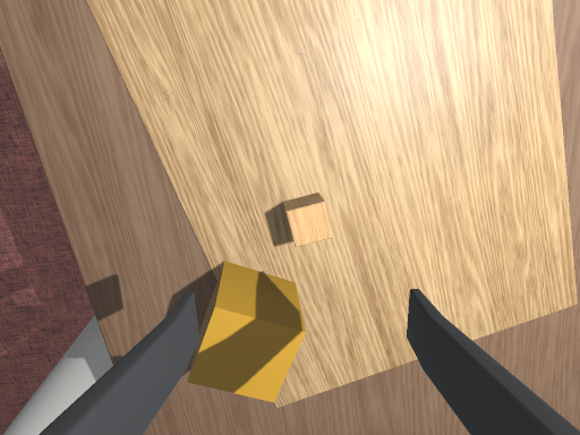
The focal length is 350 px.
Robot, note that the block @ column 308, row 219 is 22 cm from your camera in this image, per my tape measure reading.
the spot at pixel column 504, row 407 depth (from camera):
9 cm.
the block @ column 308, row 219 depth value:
22 cm.
